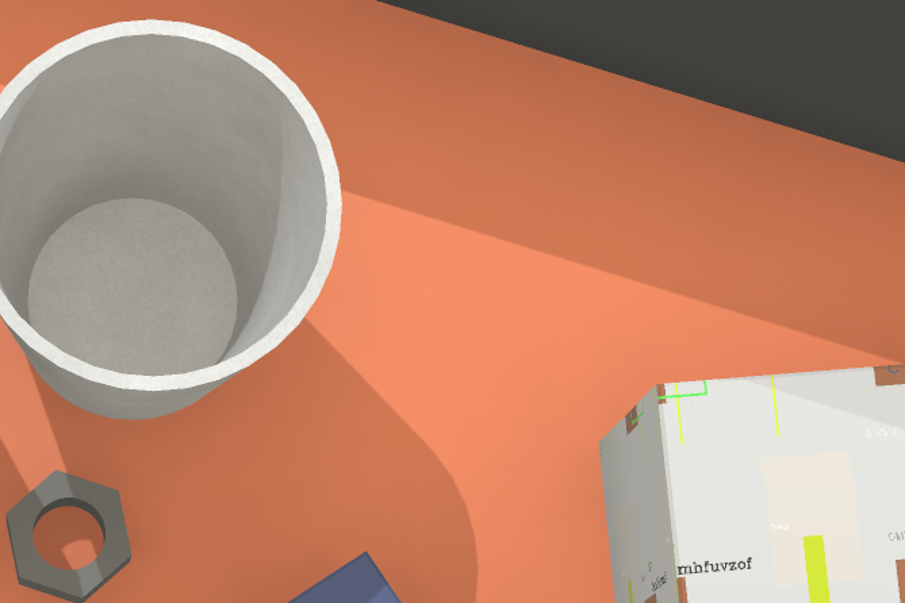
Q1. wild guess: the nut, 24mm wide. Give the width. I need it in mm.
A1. About 29mm across.

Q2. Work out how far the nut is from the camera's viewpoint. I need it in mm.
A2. Somewhere near 904mm.

